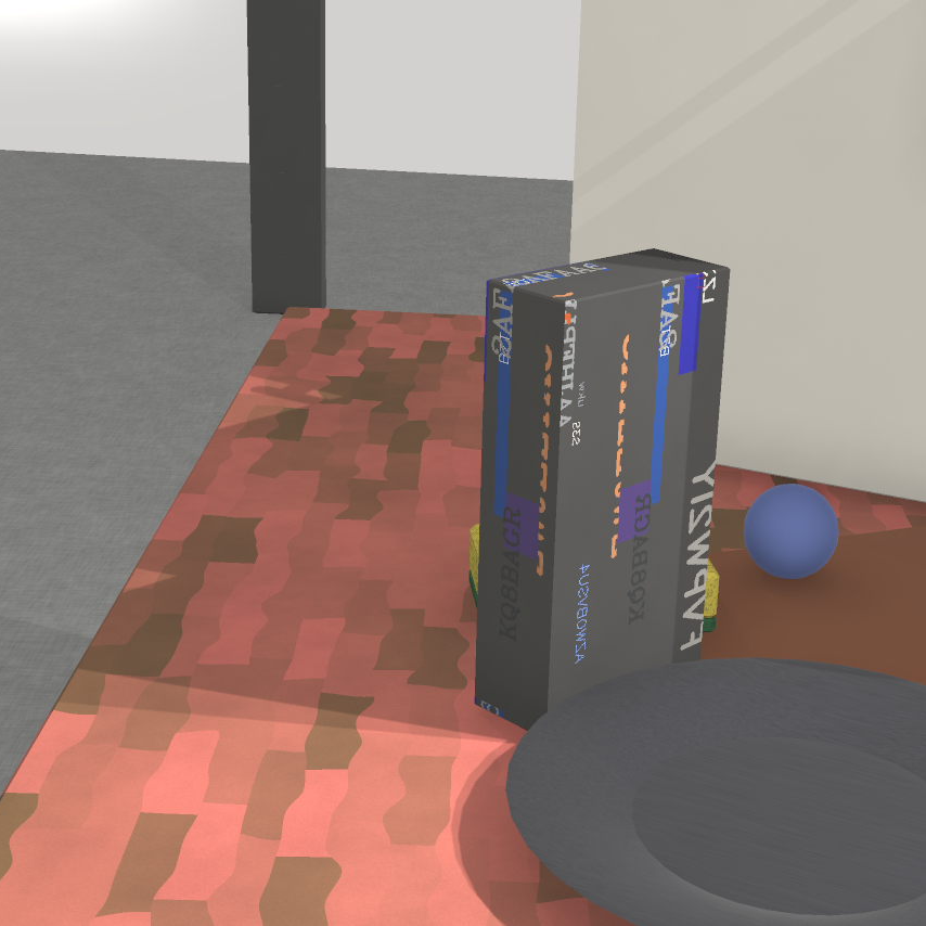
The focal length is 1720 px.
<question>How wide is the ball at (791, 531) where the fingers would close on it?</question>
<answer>4.2 centimetres</answer>
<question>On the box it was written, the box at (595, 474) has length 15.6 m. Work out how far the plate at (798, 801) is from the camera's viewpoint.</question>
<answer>58.7 centimetres</answer>
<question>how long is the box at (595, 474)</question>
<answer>About 15.6 centimetres, going by the photo. Is 15.6 m a typo?</answer>
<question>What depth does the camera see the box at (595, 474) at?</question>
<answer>60.4 centimetres</answer>
